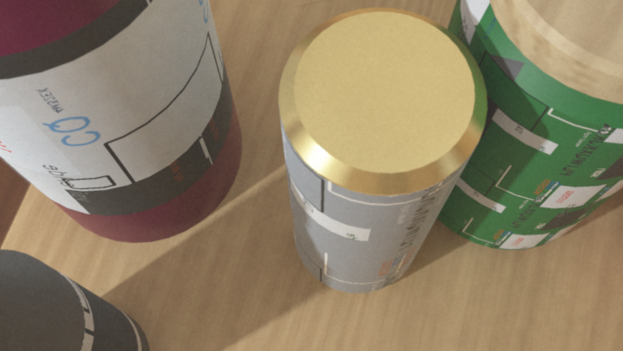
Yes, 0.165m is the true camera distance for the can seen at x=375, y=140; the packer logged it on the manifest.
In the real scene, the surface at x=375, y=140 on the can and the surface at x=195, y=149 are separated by 0.095m, point to point.
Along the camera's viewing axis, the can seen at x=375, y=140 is 0.165m out.
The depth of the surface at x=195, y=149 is 0.241m.
